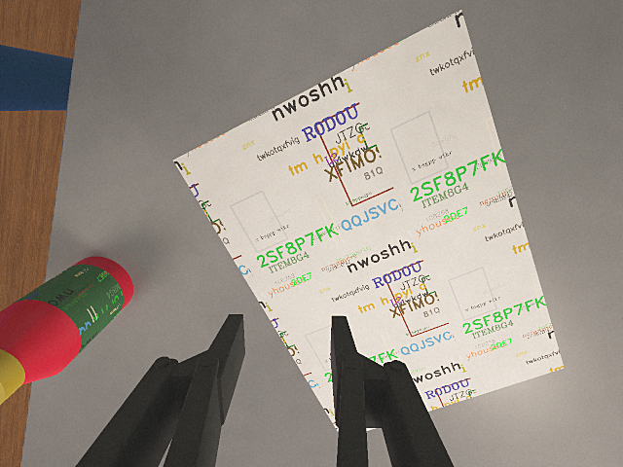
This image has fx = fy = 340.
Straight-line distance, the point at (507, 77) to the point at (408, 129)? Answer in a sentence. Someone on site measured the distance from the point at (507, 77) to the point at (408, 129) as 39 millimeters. The vector from the point at (507, 77) to the point at (408, 129) has a length of 39 millimeters.
